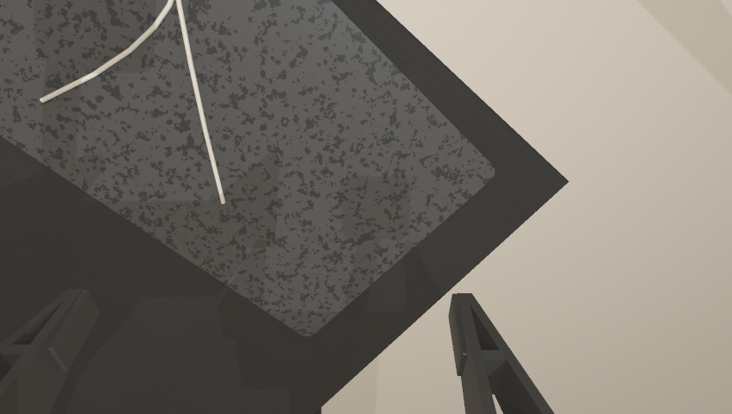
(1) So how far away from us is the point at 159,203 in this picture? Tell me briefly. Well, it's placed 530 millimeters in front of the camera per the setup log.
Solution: According to the information above, 530 millimeters.
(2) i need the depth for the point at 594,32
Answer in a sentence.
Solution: It's 1390 millimeters away.
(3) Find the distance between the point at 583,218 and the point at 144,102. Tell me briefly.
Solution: 1549 millimeters
